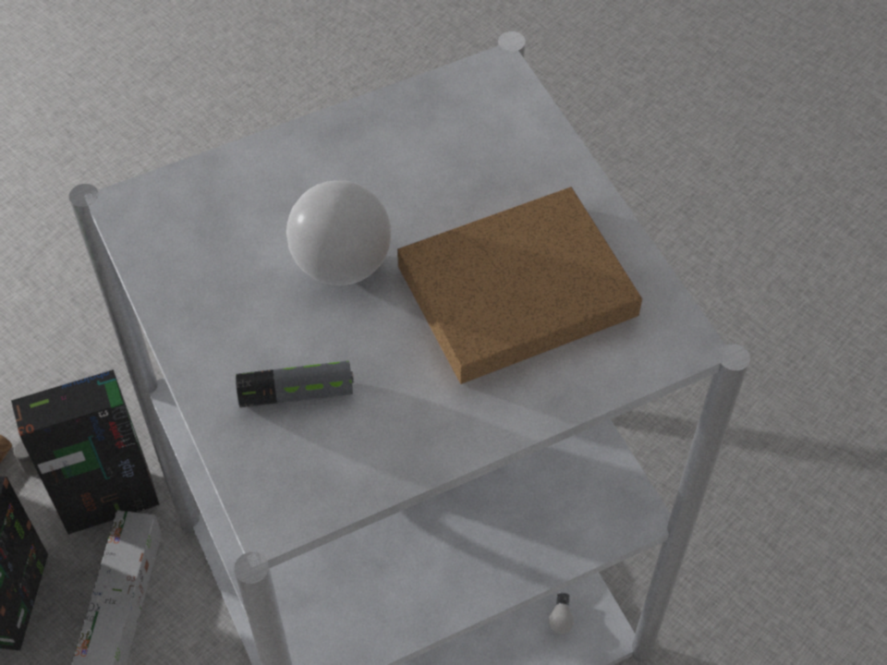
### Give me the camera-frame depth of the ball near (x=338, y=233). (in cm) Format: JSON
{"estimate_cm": 90}

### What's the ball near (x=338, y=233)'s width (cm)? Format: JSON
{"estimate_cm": 6.5}

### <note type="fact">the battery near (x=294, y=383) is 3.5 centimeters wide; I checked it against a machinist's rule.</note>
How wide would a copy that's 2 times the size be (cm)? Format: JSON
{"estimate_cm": 7}

